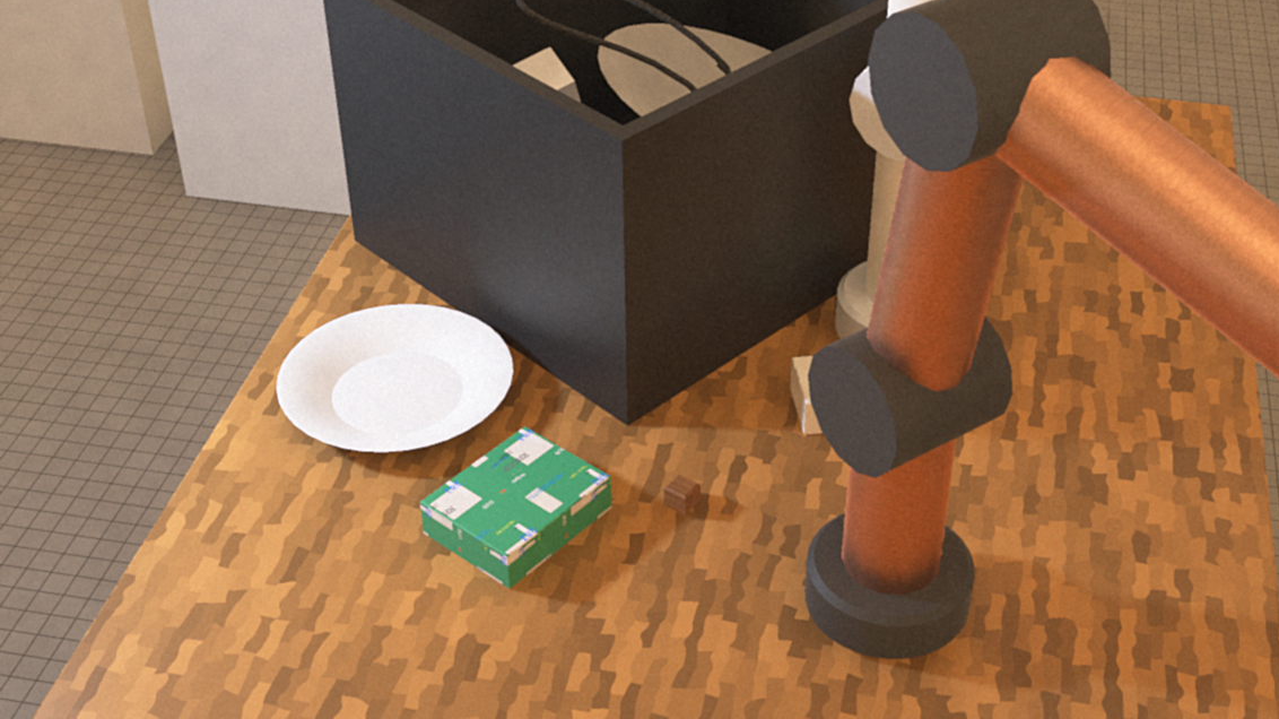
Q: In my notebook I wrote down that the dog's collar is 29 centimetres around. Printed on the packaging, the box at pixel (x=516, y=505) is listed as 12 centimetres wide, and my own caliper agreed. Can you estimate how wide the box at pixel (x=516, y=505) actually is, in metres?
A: 0.12 m
